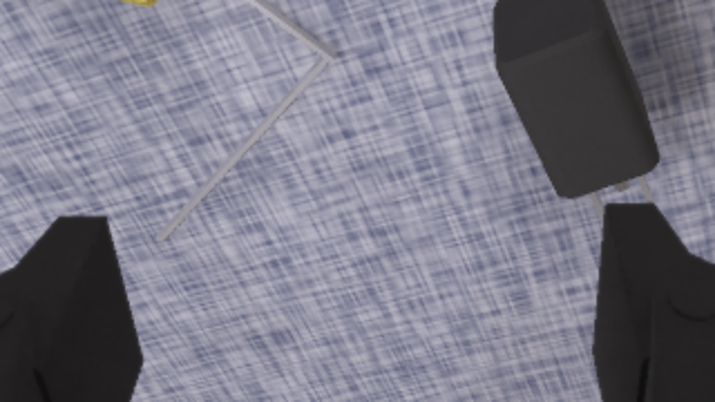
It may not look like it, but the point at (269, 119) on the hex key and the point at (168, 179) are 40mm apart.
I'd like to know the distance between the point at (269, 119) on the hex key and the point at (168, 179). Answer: 40mm.
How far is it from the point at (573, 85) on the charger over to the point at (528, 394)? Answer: 149mm.
